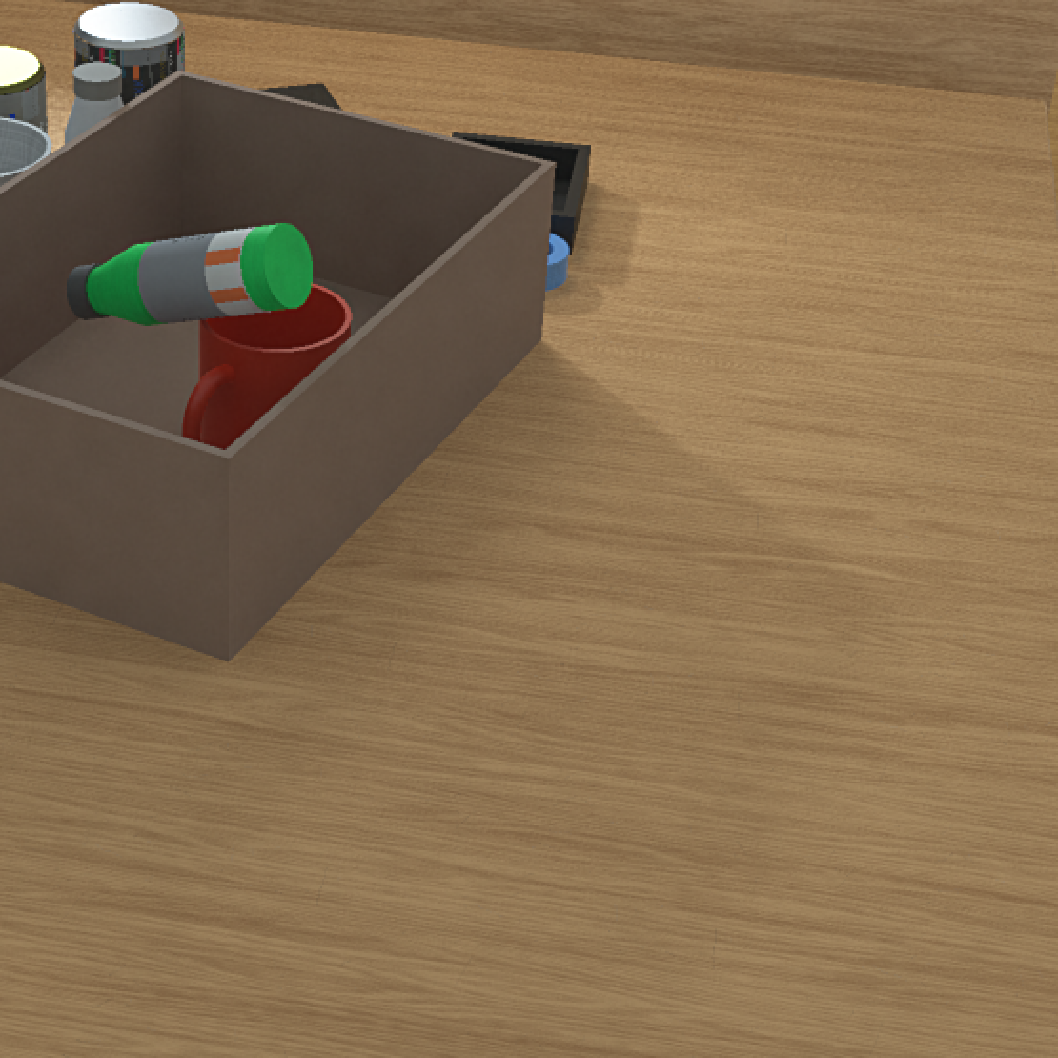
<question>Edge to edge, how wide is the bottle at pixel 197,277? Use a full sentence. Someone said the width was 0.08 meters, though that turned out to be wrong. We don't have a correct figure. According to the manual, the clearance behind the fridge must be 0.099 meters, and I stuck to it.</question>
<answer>In reality, the bottle at pixel 197,277 is 0.04 meters wide.</answer>
